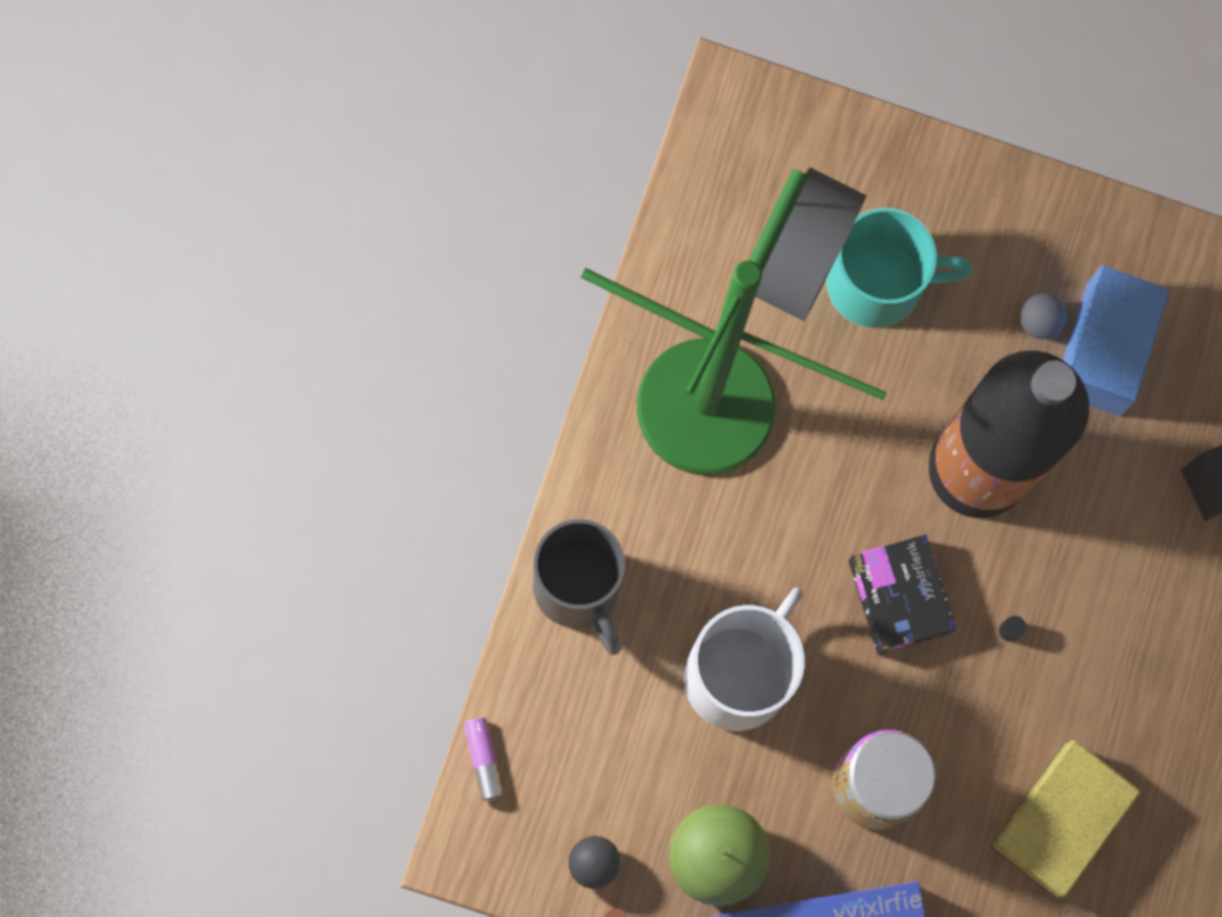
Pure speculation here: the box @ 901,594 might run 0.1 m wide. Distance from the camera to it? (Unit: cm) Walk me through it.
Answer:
True span: about 7.0 cm
Edges: (862, 606), (941, 582)
Apparent span = sqrt((941 - 862)^2 + (606 - 582)^2) = 83 px
Focal length: about 2430 px
Depth = focal length * true span / apparent span = 2430 * 7.0 / 83 = 204.9 cm
